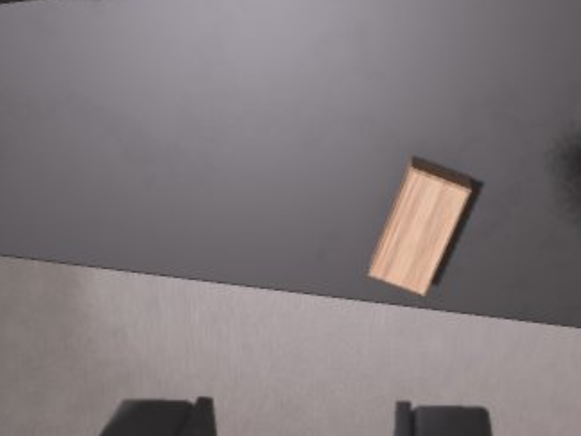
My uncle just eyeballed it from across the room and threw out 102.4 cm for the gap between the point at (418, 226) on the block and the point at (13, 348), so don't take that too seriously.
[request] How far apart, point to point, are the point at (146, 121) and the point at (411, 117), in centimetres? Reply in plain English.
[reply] Straight-line distance, the point at (146, 121) to the point at (411, 117): 12.8 cm.
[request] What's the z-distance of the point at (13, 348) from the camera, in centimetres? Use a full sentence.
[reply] The point at (13, 348) has a depth from the camera of 131.8 cm.
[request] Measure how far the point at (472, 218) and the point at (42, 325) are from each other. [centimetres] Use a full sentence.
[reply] A straight line from the point at (472, 218) to the point at (42, 325) would be 108.3 cm long.
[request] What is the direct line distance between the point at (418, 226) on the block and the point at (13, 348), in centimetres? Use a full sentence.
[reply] Taking depth into account, the point at (418, 226) on the block and the point at (13, 348) are 114 cm apart.
